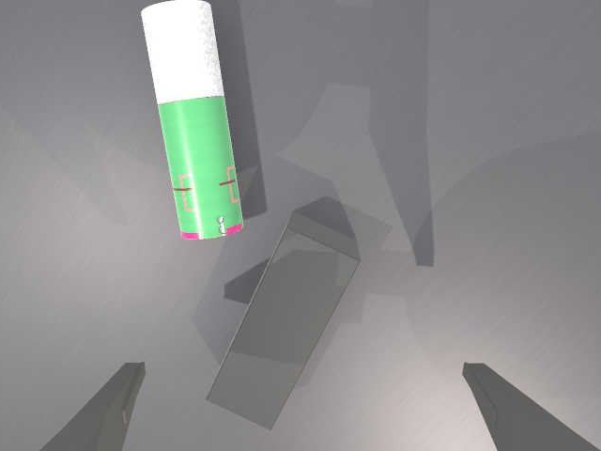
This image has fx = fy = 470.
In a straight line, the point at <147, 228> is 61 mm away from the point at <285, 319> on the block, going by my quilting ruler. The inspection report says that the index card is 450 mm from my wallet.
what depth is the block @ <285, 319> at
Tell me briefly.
The depth at the block @ <285, 319> is 147 mm.
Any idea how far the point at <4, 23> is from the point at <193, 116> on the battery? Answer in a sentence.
Measured point to point, the point at <193, 116> on the battery and the point at <4, 23> are 80 mm apart.
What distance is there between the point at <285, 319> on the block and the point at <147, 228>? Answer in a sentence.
A straight line from the point at <285, 319> on the block to the point at <147, 228> would be 61 mm long.
